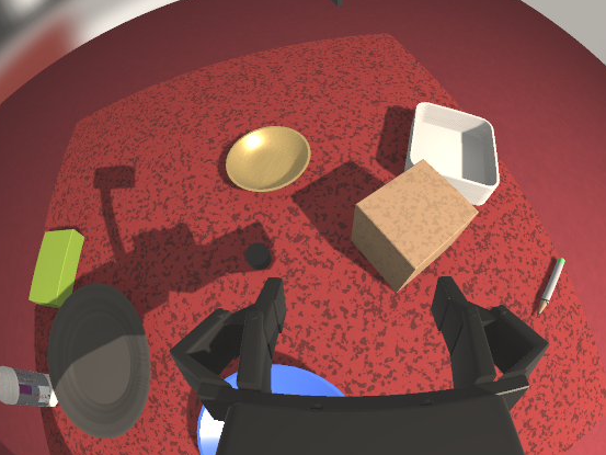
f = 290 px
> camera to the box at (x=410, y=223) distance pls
221 mm
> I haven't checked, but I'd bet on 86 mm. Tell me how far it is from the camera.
221 mm
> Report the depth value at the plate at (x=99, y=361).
253 mm
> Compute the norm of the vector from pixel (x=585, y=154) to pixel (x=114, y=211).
2261 mm
